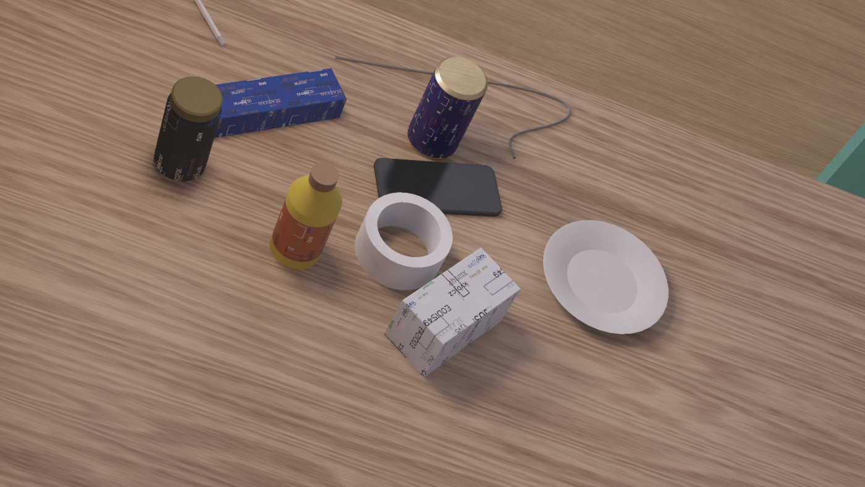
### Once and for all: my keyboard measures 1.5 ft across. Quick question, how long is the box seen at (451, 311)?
~0.5 ft

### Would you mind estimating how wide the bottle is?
~0.2 ft

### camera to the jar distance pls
~5 ft

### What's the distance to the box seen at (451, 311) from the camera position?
~5 ft

